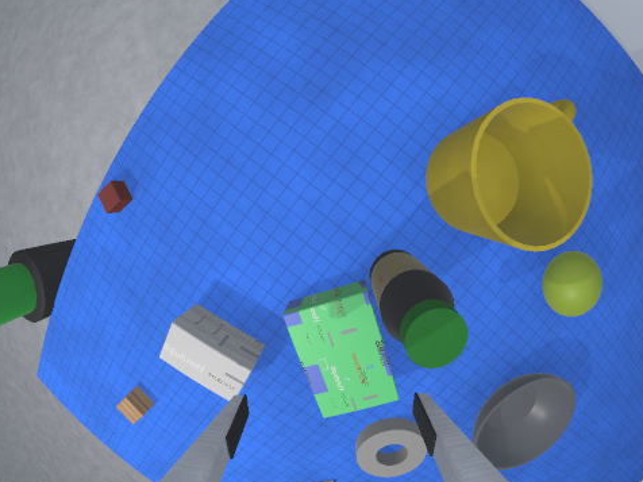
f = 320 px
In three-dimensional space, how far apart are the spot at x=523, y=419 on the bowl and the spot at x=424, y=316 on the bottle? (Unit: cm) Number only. 27
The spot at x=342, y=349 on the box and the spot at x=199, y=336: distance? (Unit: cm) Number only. 11
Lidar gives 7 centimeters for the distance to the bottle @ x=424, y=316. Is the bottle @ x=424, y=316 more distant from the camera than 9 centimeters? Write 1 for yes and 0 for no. 0
